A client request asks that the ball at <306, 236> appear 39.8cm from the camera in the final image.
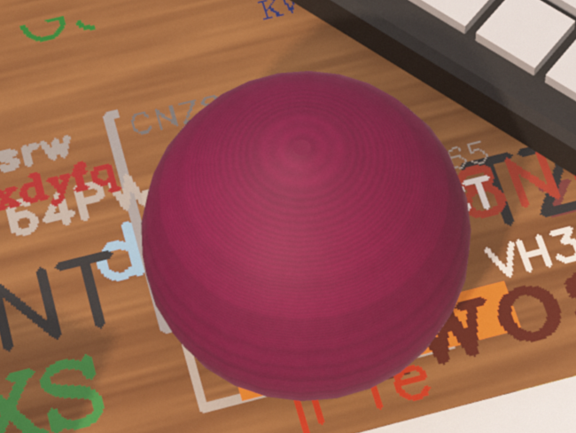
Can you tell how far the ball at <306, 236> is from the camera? 41cm
